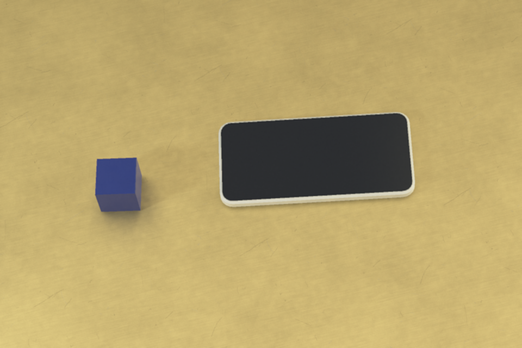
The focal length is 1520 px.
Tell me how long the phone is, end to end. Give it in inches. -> 6.1 inches end to end.
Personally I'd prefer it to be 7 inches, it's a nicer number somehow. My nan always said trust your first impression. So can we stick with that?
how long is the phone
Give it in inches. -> Probably 6.1 inches.
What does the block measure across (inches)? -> It measures about 1.4 inches.
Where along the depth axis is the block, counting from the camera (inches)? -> Estimated at 46.9 inches.
